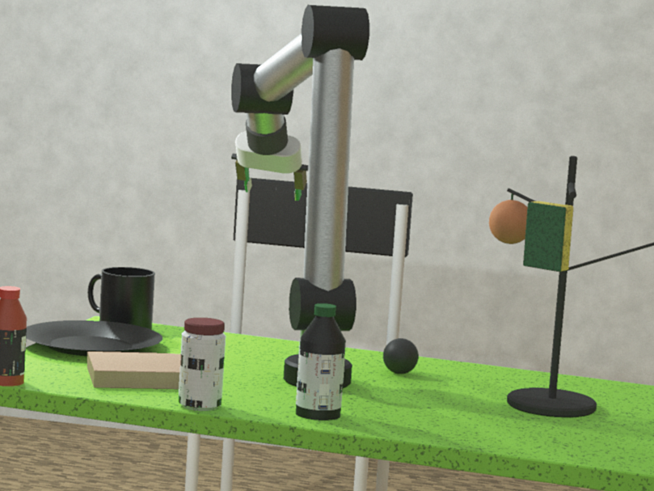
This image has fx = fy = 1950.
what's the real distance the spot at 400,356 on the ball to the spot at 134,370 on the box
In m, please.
roughly 0.44 meters
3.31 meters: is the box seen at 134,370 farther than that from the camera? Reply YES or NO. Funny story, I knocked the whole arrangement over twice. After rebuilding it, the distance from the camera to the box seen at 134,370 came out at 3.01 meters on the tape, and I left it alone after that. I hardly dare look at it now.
NO
